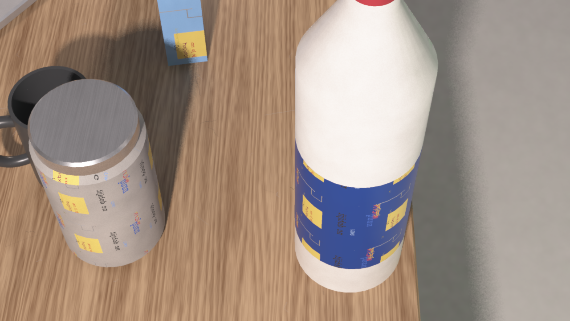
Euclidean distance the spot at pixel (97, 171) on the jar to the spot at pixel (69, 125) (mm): 40
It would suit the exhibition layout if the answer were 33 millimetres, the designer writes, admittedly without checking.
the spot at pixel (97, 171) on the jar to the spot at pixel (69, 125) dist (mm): 40
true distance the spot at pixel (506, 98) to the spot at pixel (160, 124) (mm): 1130
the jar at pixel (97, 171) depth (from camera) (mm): 638
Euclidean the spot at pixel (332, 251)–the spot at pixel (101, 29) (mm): 359
